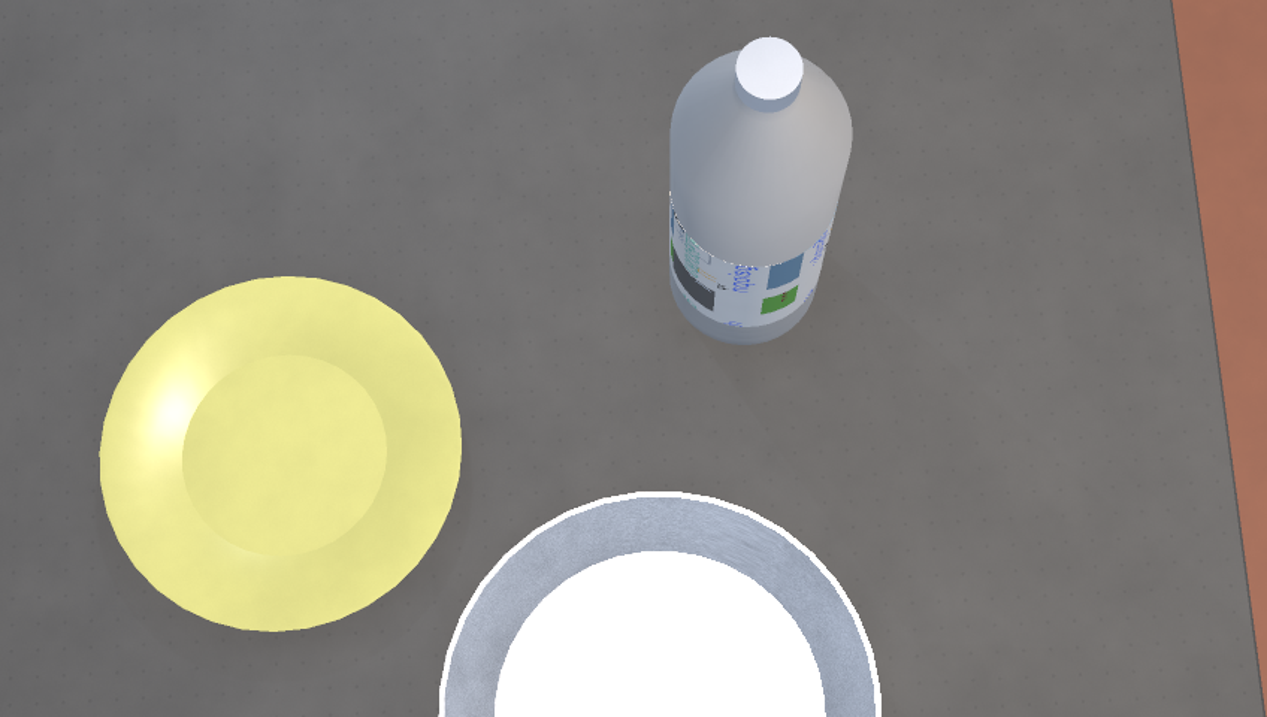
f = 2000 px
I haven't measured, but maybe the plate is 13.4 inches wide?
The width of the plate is 8.2 inches.
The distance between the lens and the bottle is 37.1 inches.
